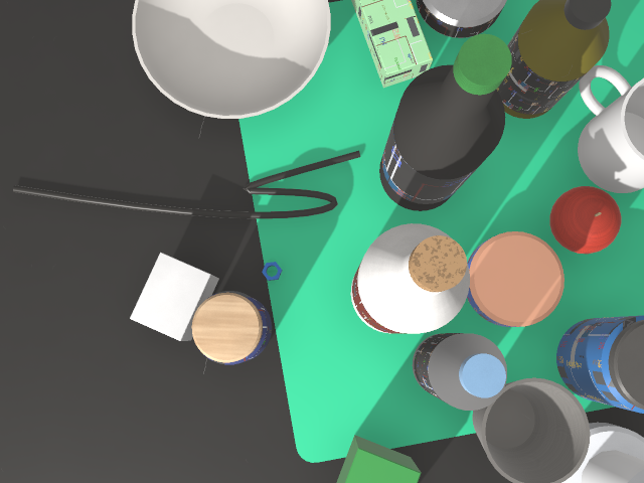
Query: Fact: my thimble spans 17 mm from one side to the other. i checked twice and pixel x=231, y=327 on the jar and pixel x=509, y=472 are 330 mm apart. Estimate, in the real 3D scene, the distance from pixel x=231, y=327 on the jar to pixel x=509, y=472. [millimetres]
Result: 330 mm
